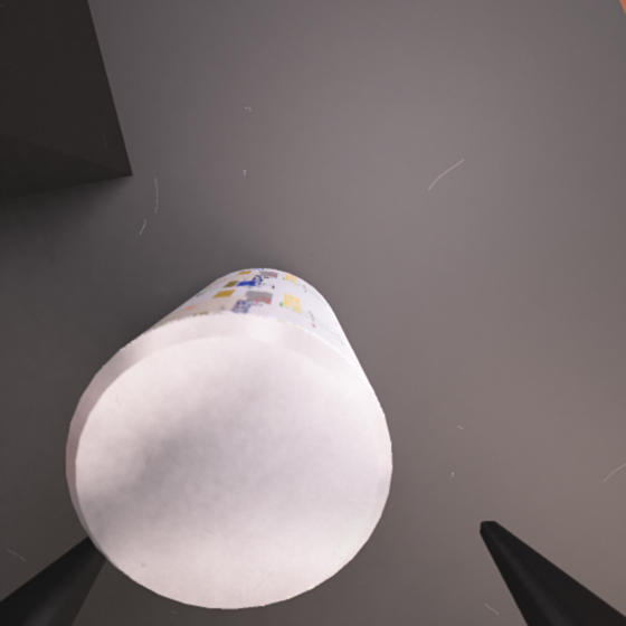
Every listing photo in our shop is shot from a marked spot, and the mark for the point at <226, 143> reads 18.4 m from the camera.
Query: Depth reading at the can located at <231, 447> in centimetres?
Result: approximately 9.3 cm
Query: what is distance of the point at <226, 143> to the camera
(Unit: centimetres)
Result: I think there's been a mix-up: it looks like 18.4 cm, not 18.4 m.
